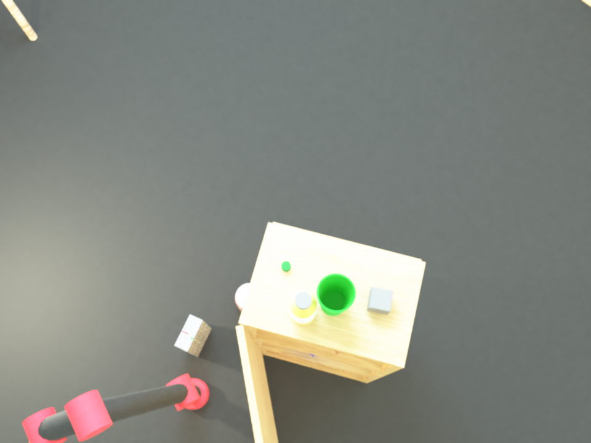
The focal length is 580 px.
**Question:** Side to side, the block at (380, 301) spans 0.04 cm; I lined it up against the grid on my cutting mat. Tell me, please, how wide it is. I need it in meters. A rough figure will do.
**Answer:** I think there's been a mix-up: it looks like 0.04 m, not 0.04 cm.

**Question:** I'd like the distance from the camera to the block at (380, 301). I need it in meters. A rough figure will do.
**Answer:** about 1.08 m

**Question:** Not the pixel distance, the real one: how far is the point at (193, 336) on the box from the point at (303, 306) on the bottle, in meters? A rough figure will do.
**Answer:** about 0.65 m

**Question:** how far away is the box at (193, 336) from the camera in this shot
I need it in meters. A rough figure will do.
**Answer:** about 1.56 m

